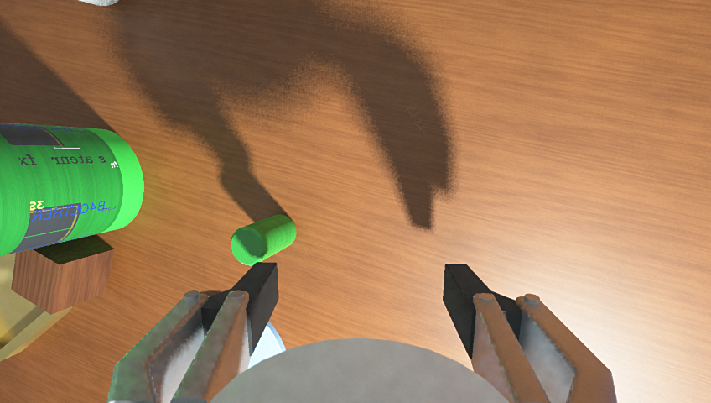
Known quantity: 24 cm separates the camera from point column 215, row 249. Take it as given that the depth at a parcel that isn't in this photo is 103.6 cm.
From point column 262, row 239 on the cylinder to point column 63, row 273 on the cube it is 15.8 cm.
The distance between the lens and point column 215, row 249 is 24 cm.
